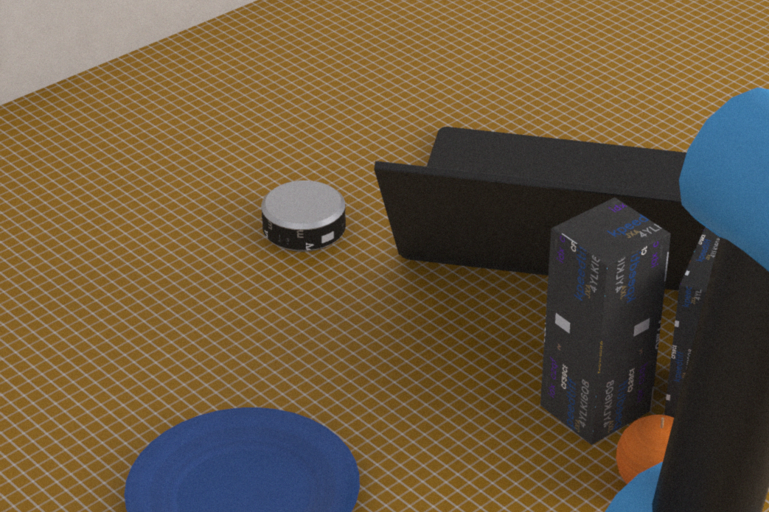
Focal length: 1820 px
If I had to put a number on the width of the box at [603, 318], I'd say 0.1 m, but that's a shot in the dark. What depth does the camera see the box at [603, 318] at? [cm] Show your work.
Physical size ≈ 10.1 cm
Opposite edges: (545, 314), (659, 327)
Size in pixels = √((659 - 545)² + (327 - 314)²) = 115 px
Depth = focal length · physical size / size in pixels = 1820 · 10.1 / 115 = 159.8 cm
